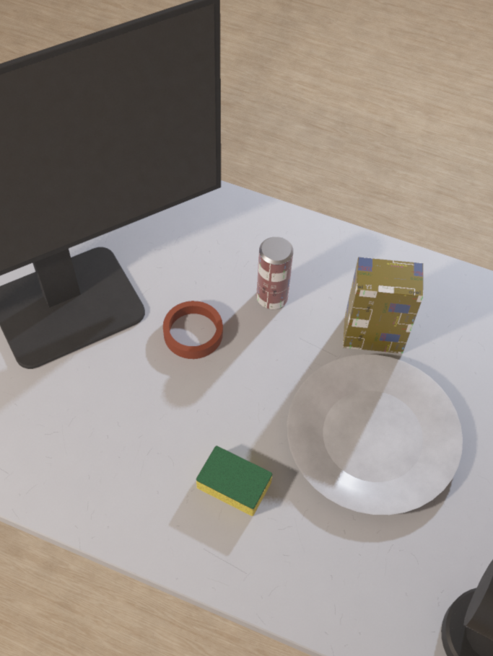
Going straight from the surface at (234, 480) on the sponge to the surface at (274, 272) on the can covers 32.5 centimetres.
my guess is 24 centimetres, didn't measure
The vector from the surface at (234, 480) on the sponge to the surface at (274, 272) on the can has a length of 32.5 centimetres.
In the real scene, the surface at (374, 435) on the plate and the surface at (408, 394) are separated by 8.8 centimetres, point to point.
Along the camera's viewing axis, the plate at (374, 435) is 127.2 centimetres out.
